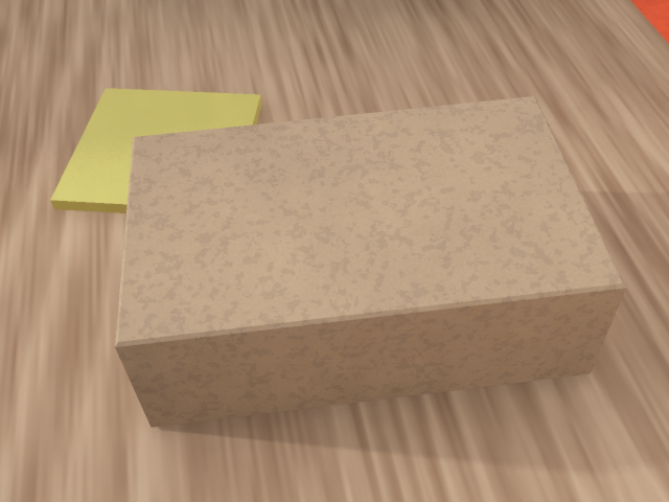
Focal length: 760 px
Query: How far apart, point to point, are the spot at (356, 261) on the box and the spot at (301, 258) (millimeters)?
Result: Approximately 13 mm.
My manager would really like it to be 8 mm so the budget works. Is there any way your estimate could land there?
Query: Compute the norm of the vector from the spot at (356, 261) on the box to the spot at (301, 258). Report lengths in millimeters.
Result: Approximately 13 mm.
